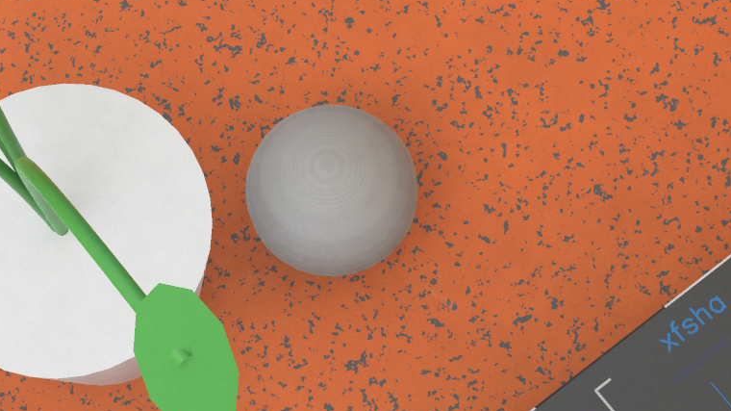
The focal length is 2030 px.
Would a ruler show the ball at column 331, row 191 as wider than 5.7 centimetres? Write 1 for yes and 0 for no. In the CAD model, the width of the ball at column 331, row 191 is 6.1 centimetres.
1.
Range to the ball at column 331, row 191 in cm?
71.2 centimetres.
